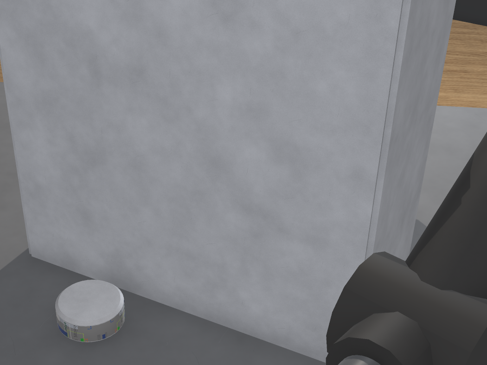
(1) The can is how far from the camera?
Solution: Close to 947 millimetres.
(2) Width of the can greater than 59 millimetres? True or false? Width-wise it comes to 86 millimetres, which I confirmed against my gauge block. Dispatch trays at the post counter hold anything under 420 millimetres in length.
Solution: True.
